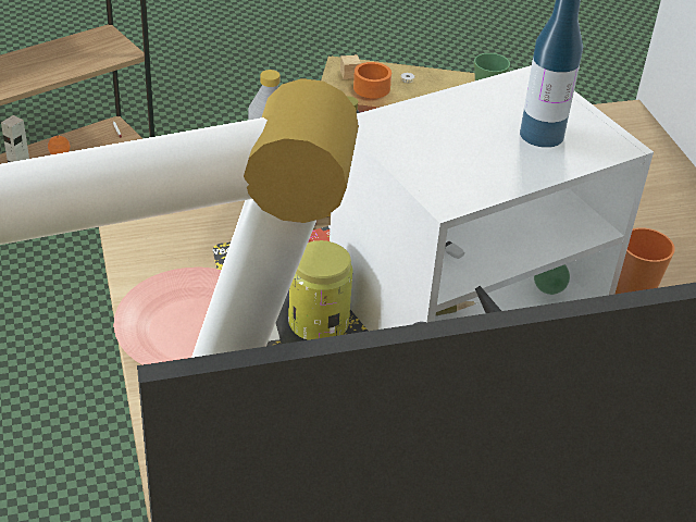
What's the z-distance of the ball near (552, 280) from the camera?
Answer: 169 centimetres.
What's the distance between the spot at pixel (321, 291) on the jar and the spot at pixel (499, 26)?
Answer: 272 centimetres.
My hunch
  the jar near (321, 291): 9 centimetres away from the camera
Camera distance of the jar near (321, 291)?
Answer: 157 centimetres.
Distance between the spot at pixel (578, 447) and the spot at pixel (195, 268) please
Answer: 74.3 centimetres.
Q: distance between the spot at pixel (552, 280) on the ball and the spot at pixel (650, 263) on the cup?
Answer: 14.1 centimetres.
